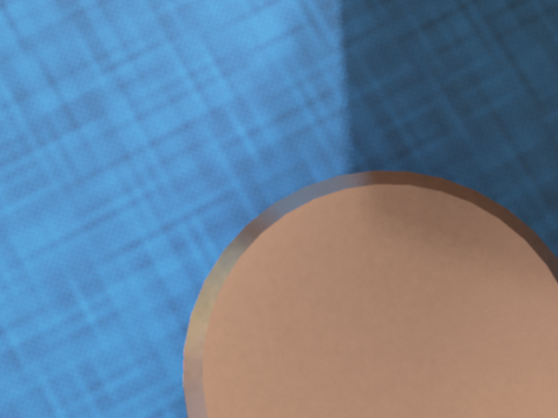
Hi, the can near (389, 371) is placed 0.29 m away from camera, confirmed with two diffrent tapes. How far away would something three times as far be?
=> 0.87 m
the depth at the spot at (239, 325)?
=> 0.291 m
